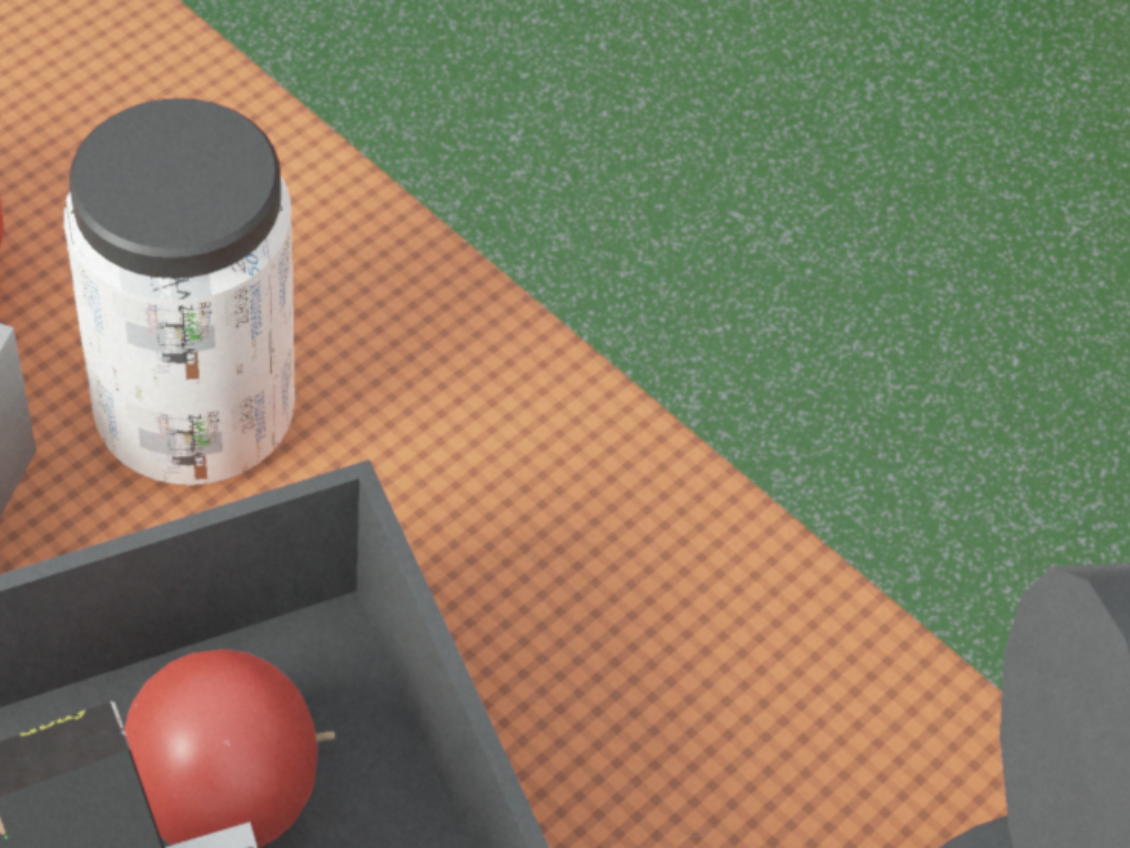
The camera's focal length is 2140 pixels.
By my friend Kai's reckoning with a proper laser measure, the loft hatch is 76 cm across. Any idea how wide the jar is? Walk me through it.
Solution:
Distance ≈ 71.6 cm
Edge pixels: (75, 293), (292, 288)
Span in pixels = √((292 − 75)² + (293 − 288)²) = 217 px
Real span = distance × span in pixels / focal length = 71.6 × 217 / 2140 = 7.3 cm
